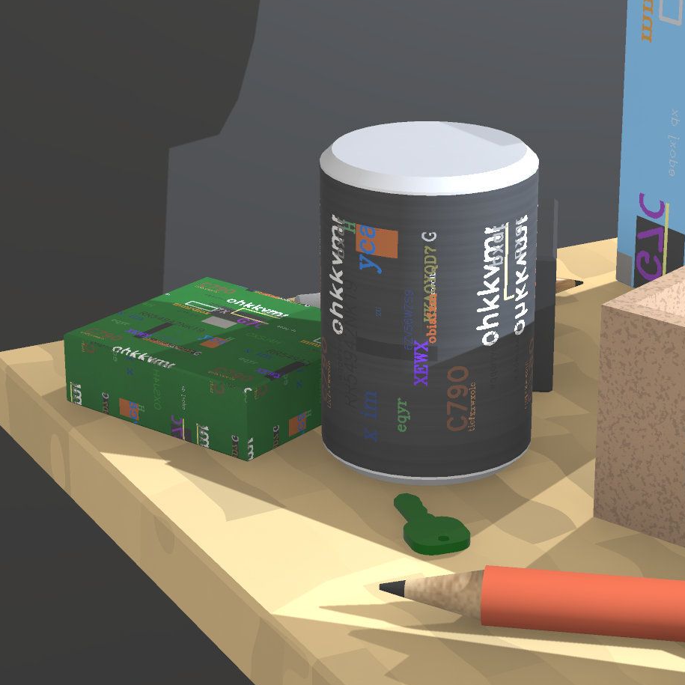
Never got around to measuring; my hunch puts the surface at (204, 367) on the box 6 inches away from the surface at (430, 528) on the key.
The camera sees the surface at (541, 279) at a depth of 33 inches.
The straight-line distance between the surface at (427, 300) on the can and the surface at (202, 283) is 6.3 inches.
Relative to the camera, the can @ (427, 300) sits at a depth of 29.6 inches.
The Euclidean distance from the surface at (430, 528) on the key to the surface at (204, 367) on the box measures 4.5 inches.
